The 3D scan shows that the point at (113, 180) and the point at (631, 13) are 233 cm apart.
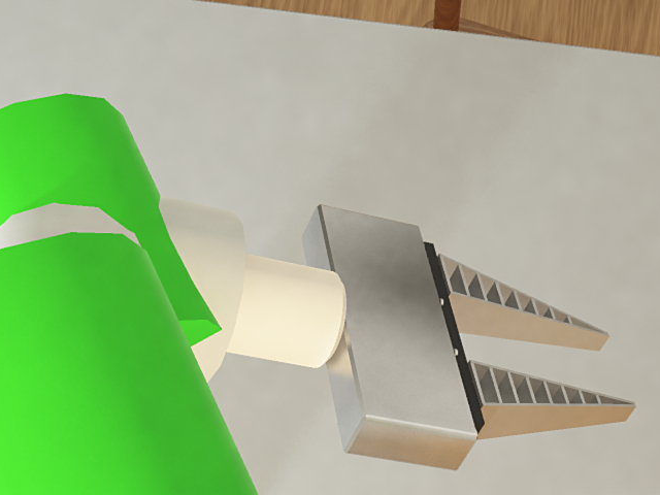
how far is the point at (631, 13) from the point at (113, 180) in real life Straight line: 233 cm.
